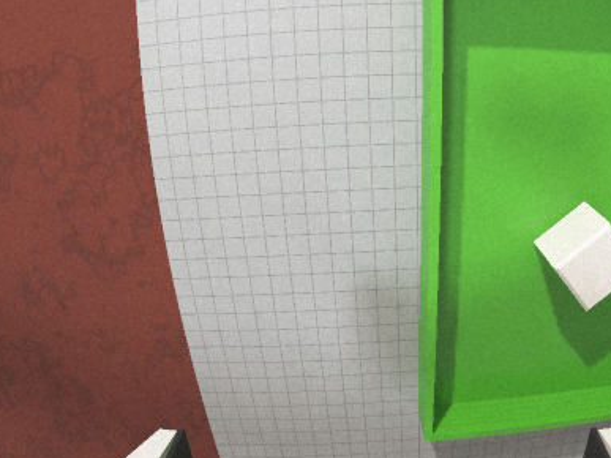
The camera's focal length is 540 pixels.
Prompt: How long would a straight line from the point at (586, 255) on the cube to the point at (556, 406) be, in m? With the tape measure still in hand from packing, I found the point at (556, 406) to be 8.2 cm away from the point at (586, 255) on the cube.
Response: 0.082

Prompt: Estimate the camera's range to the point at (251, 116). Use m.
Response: 0.182

